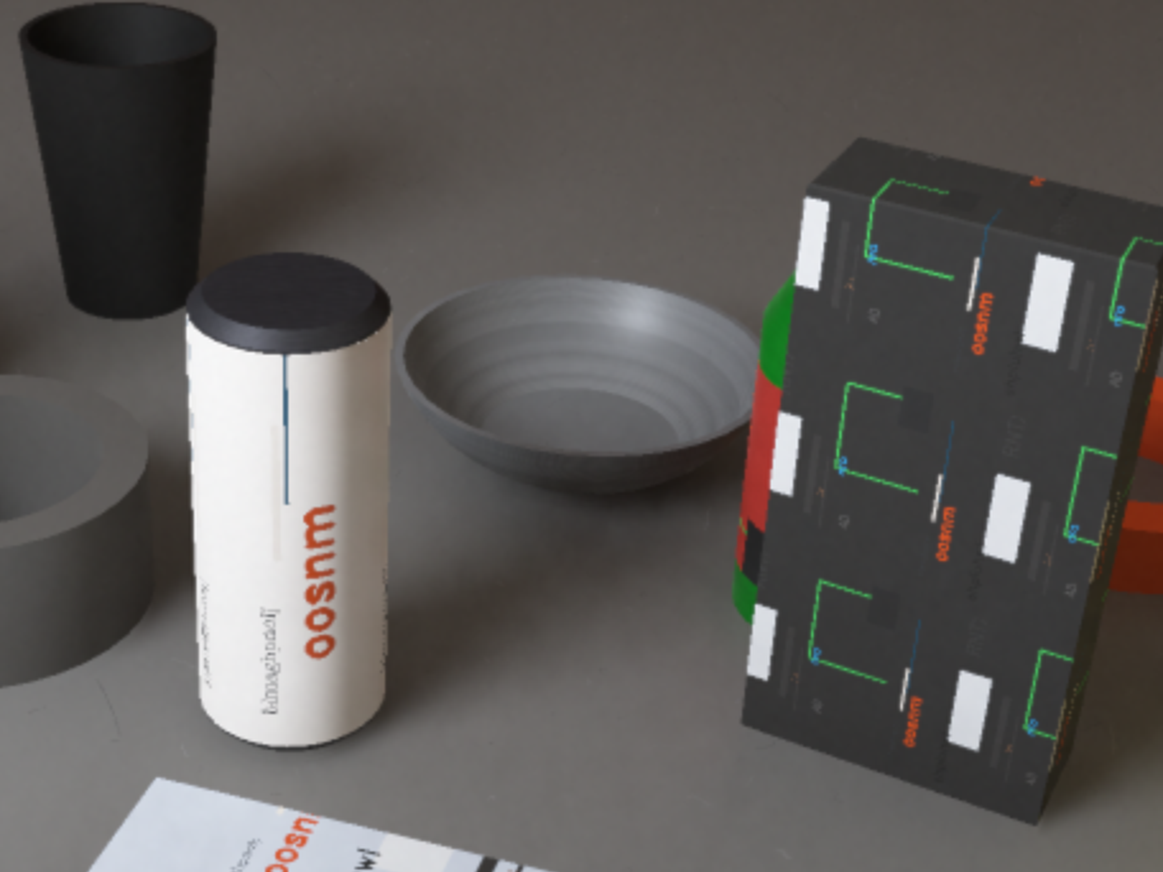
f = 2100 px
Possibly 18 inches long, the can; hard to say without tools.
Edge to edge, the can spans 2 inches.
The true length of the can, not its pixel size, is 5.5 inches.
